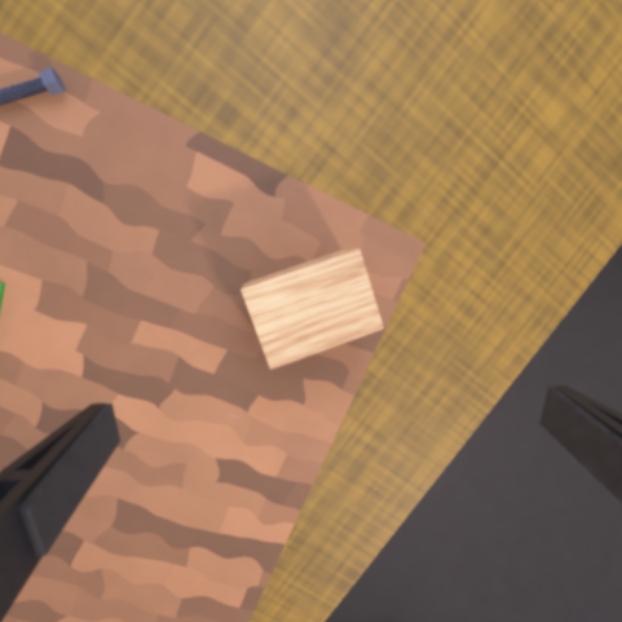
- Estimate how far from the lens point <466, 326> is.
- About 21.8 centimeters
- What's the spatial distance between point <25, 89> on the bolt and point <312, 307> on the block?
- About 16.2 centimeters
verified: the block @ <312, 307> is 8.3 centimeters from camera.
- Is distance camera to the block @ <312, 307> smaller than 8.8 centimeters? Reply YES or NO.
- YES
